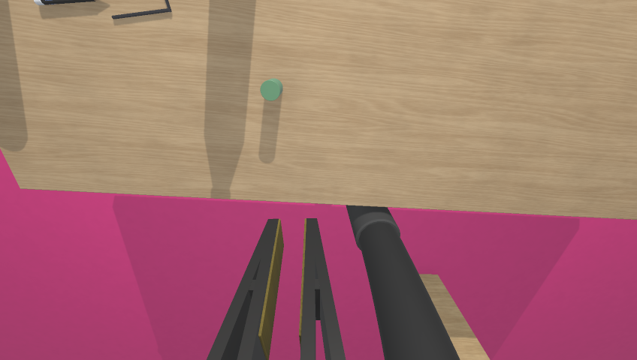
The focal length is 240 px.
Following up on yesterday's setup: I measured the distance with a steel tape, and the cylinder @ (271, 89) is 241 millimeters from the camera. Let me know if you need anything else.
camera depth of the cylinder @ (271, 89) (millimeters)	241
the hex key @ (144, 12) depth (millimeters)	235
